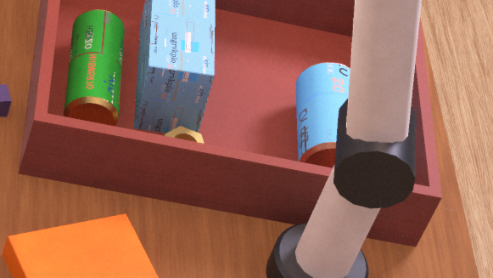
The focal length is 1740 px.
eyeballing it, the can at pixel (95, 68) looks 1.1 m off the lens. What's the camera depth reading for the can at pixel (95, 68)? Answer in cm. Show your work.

Real size ≈ 5.3 cm
Edges: (68, 63), (121, 69)
Size in pixels = √((121 - 68)² + (69 - 63)²) = 53 px
Distance from the camera = focal length · real size / size in pixels = 1740 · 5.3 / 53 = 174.0 cm
